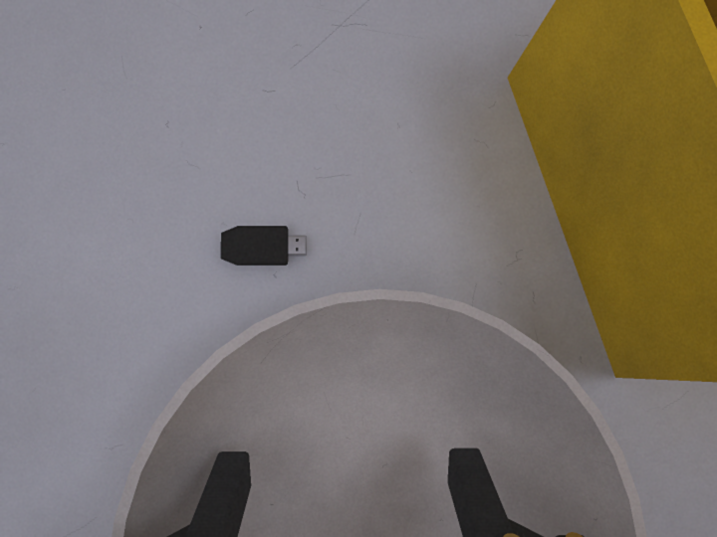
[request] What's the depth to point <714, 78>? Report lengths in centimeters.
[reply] around 11.9 centimeters
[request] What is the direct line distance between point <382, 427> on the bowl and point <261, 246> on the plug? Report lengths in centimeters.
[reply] around 8.1 centimeters
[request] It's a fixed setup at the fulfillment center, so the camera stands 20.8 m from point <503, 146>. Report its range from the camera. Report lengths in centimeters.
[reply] 20.8 m can't be right. It looks like about 20.8 centimeters.
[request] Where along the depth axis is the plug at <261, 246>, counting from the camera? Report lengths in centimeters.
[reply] around 18.8 centimeters
